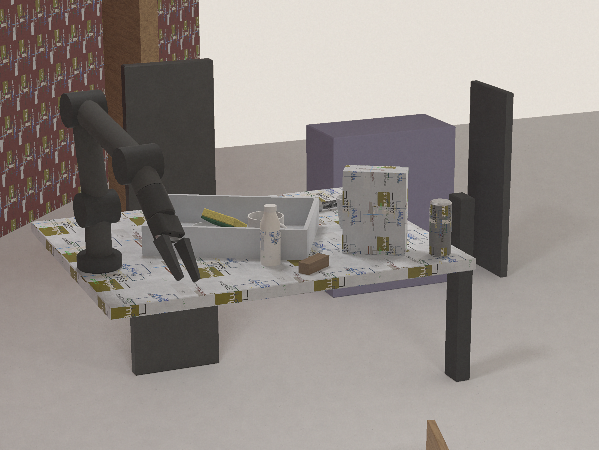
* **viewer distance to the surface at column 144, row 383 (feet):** 16.8
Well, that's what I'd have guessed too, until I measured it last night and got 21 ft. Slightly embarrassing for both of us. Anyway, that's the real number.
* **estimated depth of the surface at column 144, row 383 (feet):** 21
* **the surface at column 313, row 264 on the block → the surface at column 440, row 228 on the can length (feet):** 1.3
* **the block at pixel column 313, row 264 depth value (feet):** 14.5
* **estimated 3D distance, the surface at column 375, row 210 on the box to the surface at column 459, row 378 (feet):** 6.6
